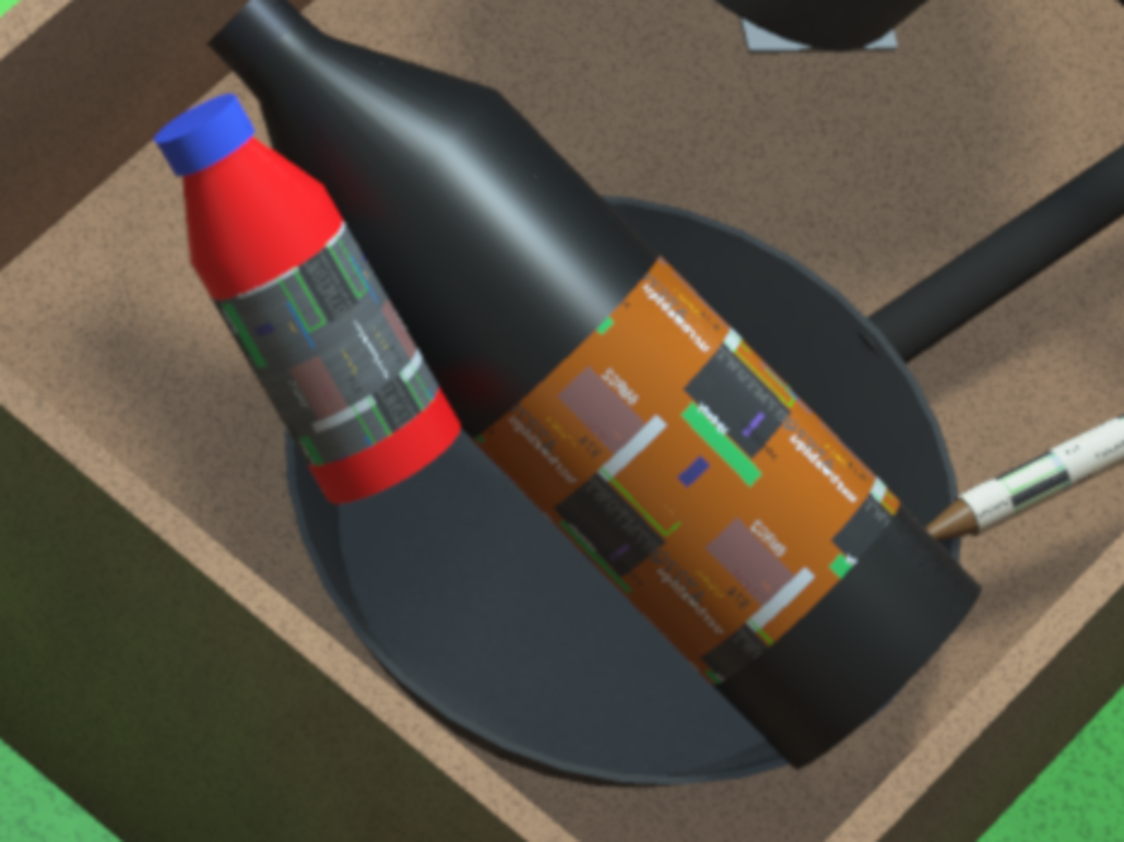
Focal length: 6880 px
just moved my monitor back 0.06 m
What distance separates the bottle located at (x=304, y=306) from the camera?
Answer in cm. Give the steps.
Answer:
True size: about 13.8 cm
Opposite edges: (190, 109), (401, 476)
Size in the image = sqrt((401 - 190)^2 + (476 - 109)^2) = 423 px
Depth = focal length * true size / size in the image = 6880 * 13.8 / 423 = 224.5 cm
